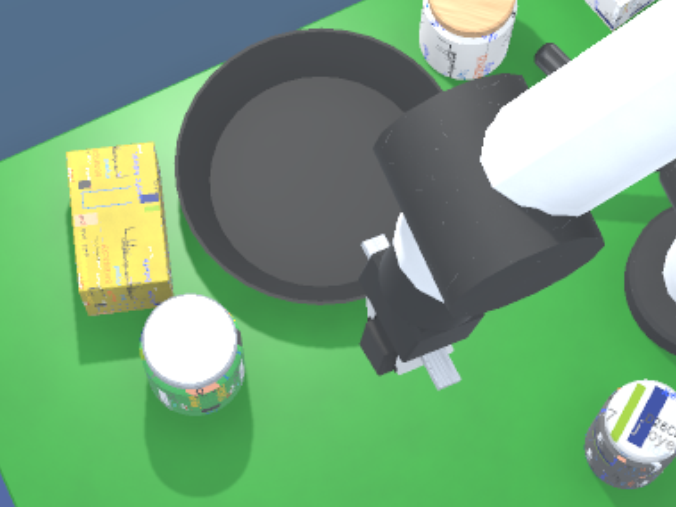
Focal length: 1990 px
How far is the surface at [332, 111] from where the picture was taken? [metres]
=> 1.68 m from the camera.
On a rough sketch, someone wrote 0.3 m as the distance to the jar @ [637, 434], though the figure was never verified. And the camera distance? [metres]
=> 1.49 m or so.
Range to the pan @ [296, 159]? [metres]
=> Depth: 1.67 m.
